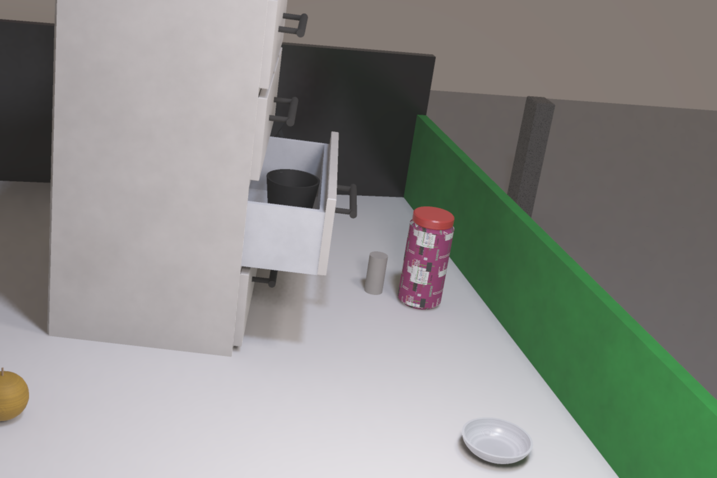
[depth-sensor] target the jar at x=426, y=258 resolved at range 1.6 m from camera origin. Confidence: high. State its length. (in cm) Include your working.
Distance from the camera = 160.0 cm (your figure)
Opposite edges: (418, 309), (435, 207)
Size in pixels = √((435 - 418)² + (309 - 207)²) = 103 px
Focal length ≈ 1030 px
Physical size = distance from the camera × size in pixels / focal length = 160.0 × 103 / 1030 = 16.0 cm
